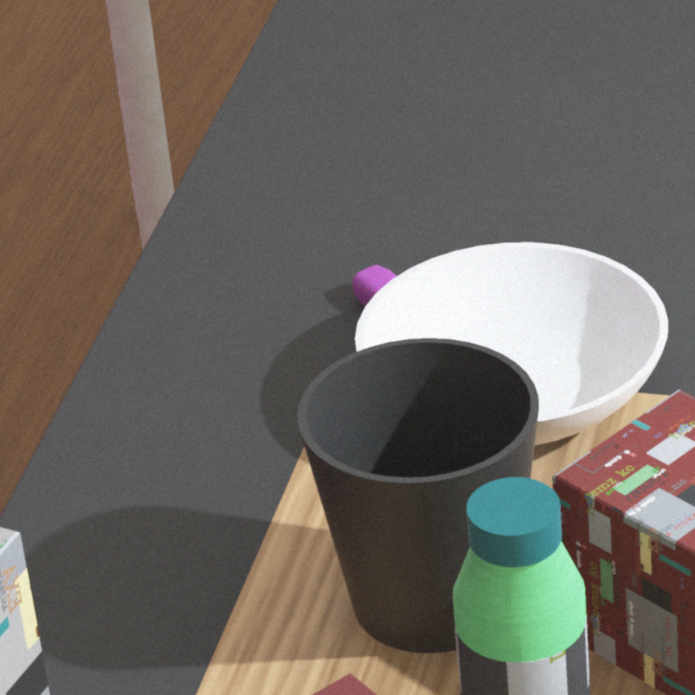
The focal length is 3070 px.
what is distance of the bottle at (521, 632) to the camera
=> 98.6 centimetres
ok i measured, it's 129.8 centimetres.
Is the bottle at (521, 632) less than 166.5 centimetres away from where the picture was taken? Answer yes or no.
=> Yes
